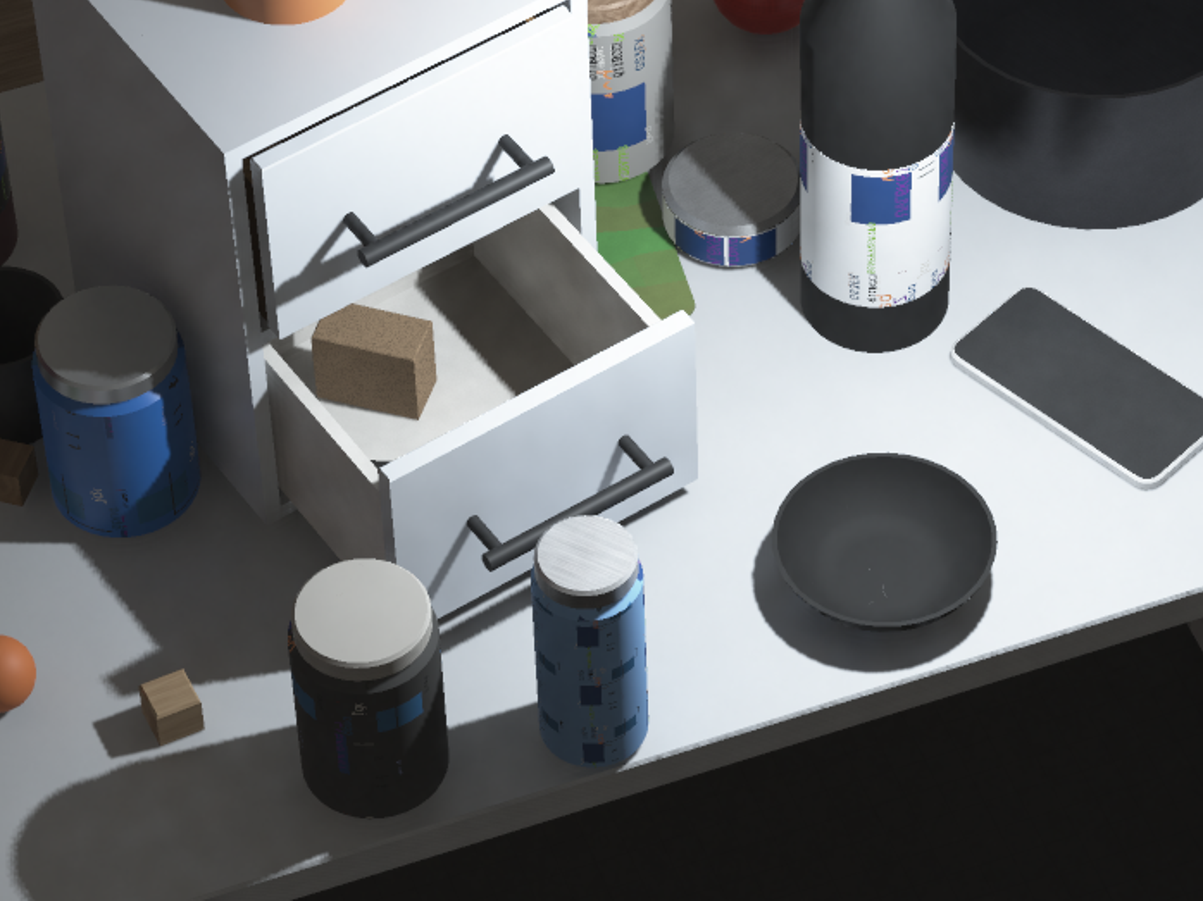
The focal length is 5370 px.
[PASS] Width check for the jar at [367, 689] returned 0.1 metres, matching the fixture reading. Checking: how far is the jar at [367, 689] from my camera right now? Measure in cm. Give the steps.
Actual size ~ 10.0 cm (given)
Opposite edges: (294, 695), (441, 681)
Size in pixels = sqrt((441 - 294)**2 + (695 - 681)**2) = 148 px
Distance = focal length * actual size / size in pixels = 5370 * 10.0 / 148 = 362.8 cm
